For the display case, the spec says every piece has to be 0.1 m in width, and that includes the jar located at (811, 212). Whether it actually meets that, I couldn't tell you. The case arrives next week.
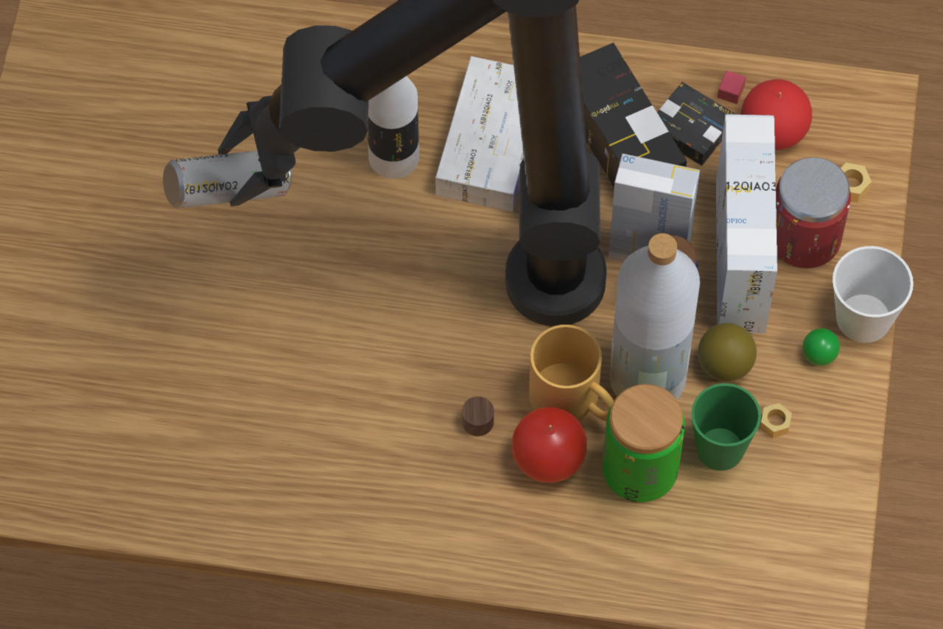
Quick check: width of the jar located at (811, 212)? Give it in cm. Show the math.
Distance ≈ 350.5 cm
Opposite edges: (776, 212), (847, 212)
Size in the image = 847 - 776 = 71 px
Focal length ≈ 3090 px
Physical size = distance × size in the image / focal length = 350.5 × 71 / 3090 = 8.1 cm
